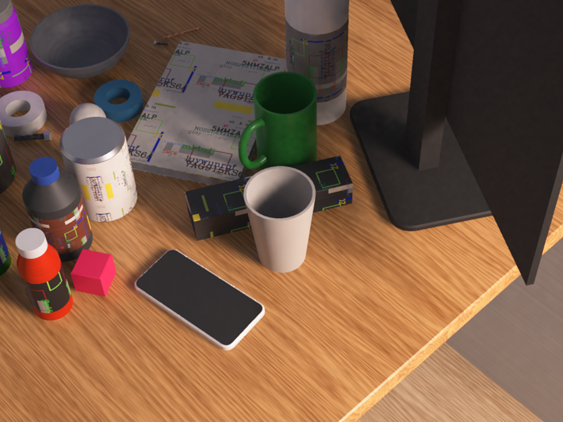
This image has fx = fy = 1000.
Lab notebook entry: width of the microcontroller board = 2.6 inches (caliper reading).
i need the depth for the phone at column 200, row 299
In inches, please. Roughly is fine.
Relative to the camera, the phone at column 200, row 299 sits at a depth of 44 inches.
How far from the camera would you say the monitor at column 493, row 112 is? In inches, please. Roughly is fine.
The depth of the monitor at column 493, row 112 is 39 inches.
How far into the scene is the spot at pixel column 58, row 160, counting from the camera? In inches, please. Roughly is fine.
The spot at pixel column 58, row 160 sits 49 inches from the camera.
